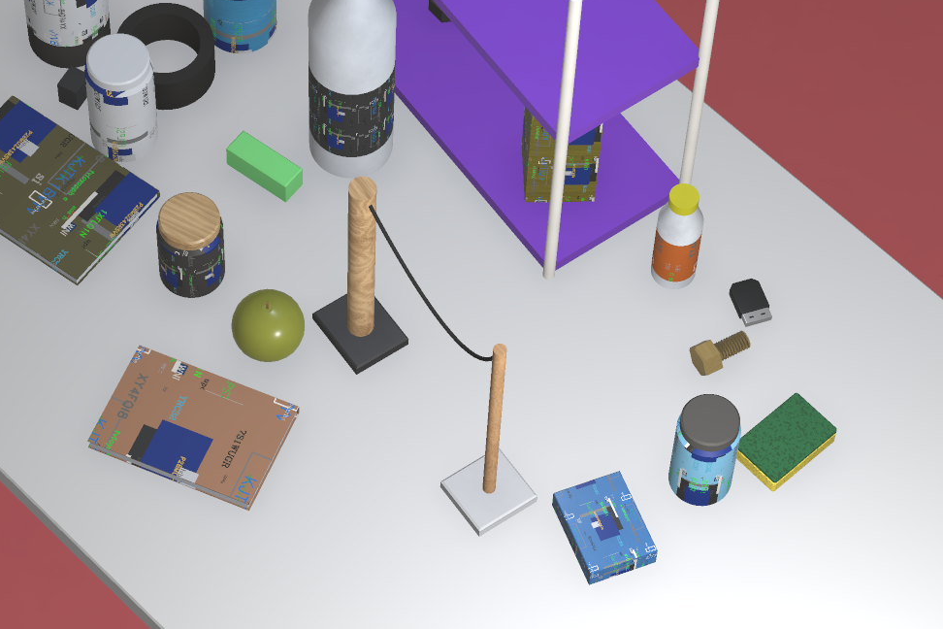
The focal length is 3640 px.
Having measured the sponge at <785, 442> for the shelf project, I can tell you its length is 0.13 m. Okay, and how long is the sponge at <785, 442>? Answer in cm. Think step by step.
Real span ≈ 13.0 cm (your figure)
So the length is 13.0 cm.
